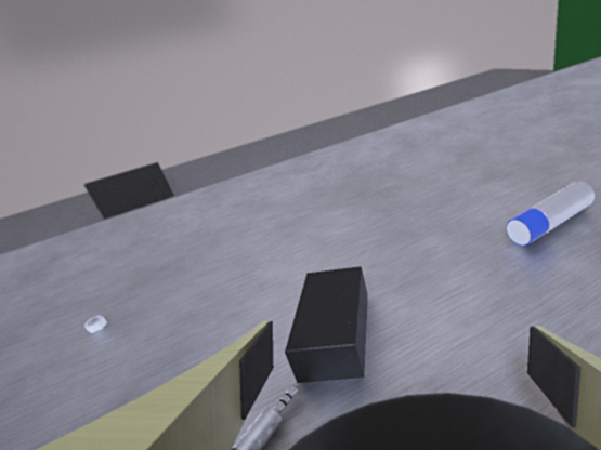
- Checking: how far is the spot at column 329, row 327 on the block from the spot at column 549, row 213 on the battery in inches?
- 6 inches
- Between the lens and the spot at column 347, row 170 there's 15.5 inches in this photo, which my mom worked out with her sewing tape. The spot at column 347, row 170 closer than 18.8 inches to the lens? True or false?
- true
